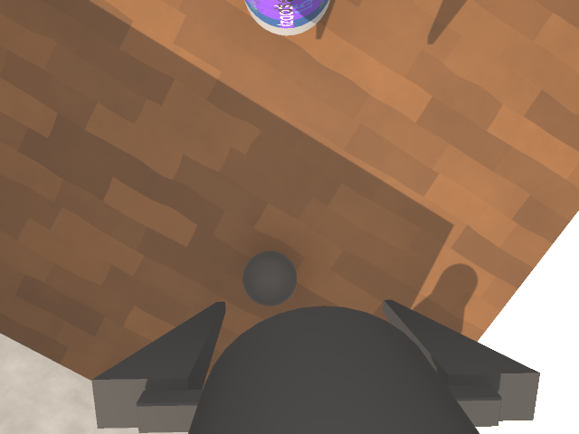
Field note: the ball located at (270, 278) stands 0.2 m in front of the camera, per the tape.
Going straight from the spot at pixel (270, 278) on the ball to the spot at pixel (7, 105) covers 0.2 m.
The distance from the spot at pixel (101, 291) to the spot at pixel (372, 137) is 0.21 m.
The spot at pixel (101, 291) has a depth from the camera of 0.24 m.
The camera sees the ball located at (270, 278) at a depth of 0.2 m.
